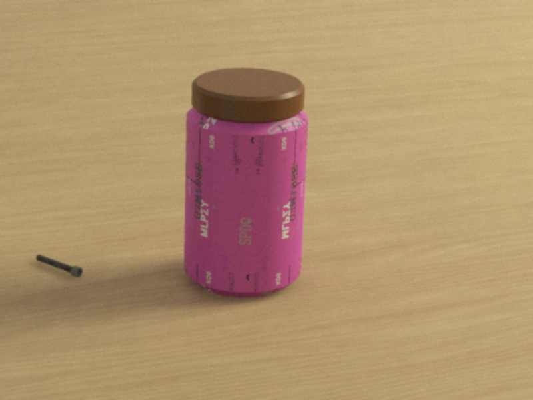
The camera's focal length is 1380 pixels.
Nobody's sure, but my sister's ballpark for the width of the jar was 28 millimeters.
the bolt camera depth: 802 millimeters
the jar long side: 130 millimeters
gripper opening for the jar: 67 millimeters
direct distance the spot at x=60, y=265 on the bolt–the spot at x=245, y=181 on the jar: 130 millimeters
